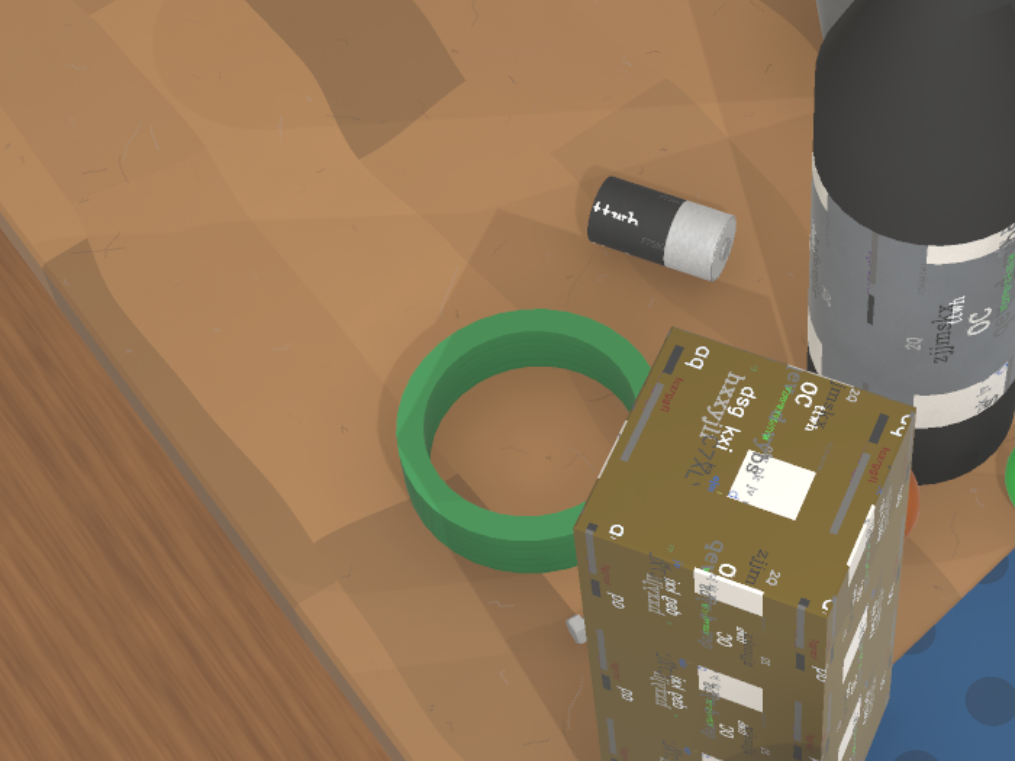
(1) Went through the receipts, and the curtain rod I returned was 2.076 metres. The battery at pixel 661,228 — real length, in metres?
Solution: 0.053
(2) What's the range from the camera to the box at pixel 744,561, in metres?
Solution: 0.713
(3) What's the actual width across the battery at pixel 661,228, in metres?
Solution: 0.025
